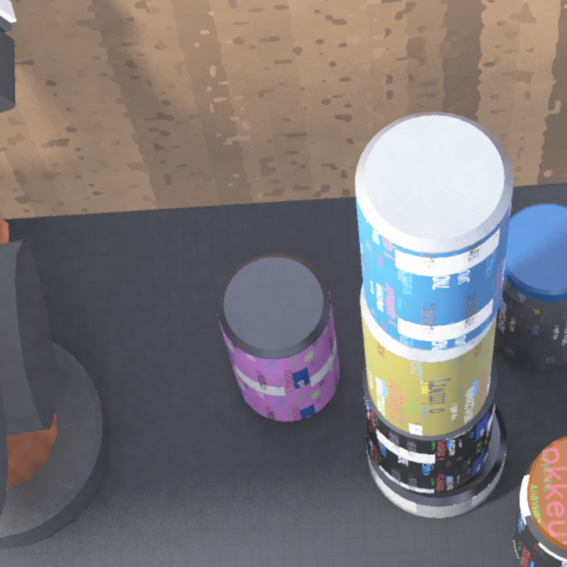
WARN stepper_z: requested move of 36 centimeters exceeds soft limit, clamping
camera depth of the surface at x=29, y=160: 151 centimeters
